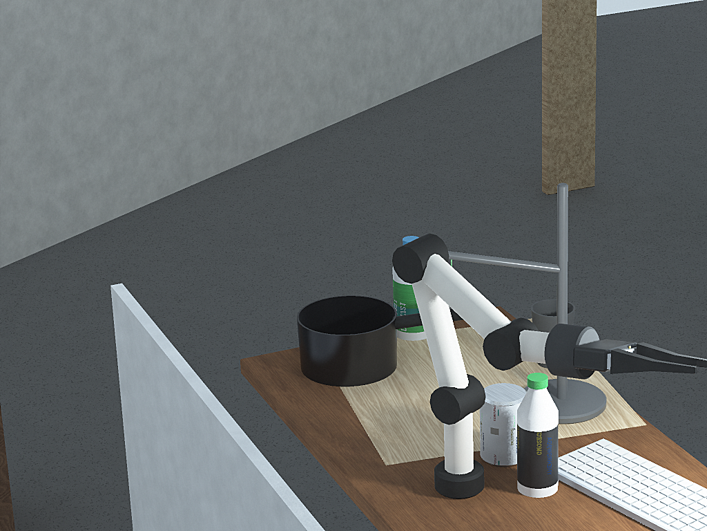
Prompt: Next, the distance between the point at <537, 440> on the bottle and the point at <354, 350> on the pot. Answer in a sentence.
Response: Taking depth into account, the point at <537, 440> on the bottle and the point at <354, 350> on the pot are 48 cm apart.

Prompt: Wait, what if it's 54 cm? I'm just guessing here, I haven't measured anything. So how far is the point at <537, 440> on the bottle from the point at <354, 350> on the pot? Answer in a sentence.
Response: The Euclidean distance from the point at <537, 440> on the bottle to the point at <354, 350> on the pot measures 48 cm.

